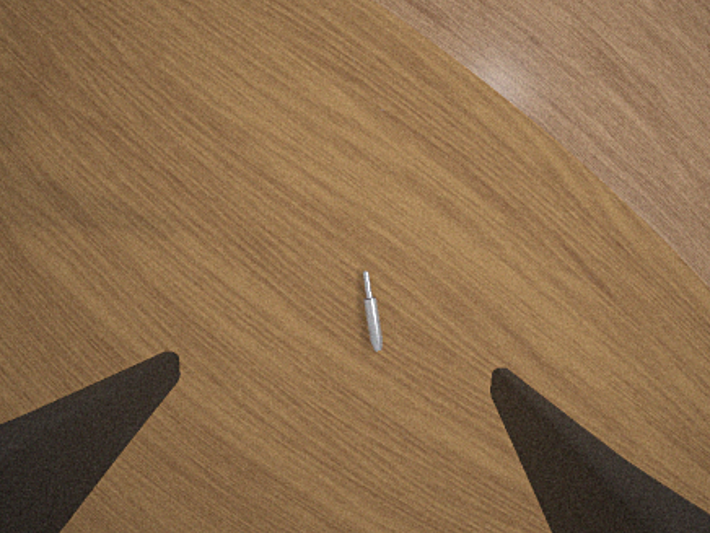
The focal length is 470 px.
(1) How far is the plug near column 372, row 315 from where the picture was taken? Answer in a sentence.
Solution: The plug near column 372, row 315 sits about 29.7 centimeters away.
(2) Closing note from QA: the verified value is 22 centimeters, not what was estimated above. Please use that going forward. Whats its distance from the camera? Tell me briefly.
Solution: 22 centimeters.
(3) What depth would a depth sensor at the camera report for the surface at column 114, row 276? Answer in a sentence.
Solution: The camera is 23 centimeters from the surface at column 114, row 276.
